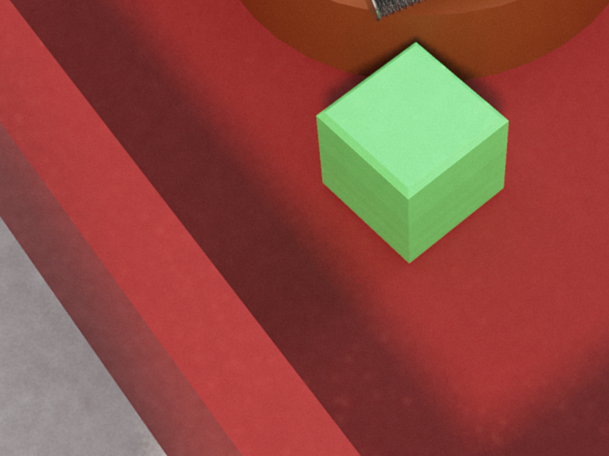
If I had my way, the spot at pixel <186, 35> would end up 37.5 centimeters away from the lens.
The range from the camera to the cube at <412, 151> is 31.5 centimeters.
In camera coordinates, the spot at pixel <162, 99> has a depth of 35.9 centimeters.
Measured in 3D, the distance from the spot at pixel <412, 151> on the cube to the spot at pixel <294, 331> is 4.4 centimeters.
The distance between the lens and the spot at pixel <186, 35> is 36.8 centimeters.
